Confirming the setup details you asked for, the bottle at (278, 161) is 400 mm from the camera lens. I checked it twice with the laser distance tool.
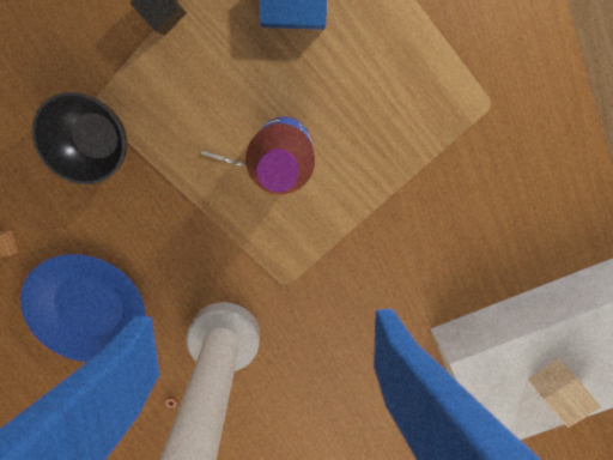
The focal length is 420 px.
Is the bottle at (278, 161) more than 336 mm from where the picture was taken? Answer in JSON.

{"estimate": true}

